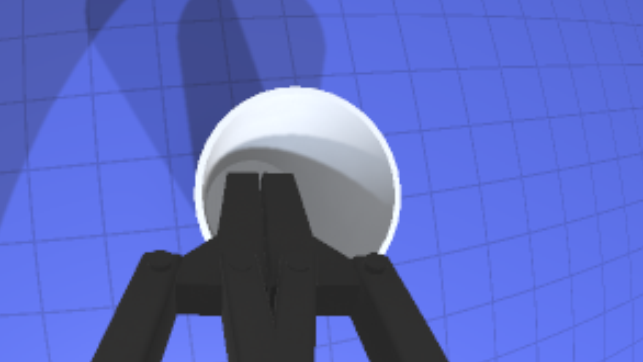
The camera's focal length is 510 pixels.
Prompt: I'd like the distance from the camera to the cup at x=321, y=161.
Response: ~10.7 inches.

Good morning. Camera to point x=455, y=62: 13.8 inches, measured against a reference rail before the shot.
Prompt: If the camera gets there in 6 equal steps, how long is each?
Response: 2.3 inches.

